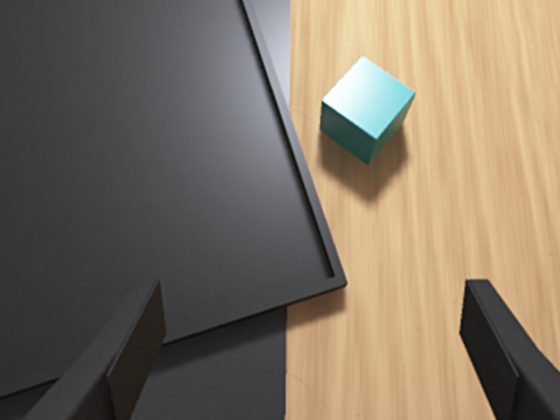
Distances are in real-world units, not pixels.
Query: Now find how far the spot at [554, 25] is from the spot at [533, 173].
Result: Estimated: 0.127 meters.
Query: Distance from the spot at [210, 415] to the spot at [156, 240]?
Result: About 0.108 meters.
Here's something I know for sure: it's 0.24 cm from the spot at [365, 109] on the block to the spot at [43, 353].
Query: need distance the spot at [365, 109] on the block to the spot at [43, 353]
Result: It looks closer to 0.238 meters, so I'd double-check that 0.24 cm.
